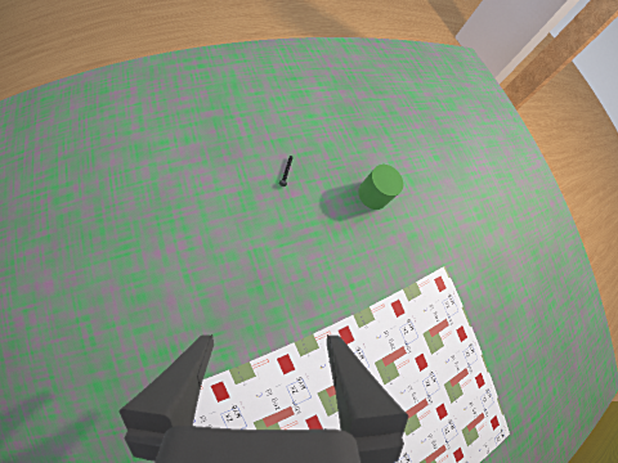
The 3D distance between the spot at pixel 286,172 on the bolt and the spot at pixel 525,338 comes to 32.7 centimeters.
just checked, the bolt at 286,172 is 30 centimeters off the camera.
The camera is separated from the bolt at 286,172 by 30 centimeters.
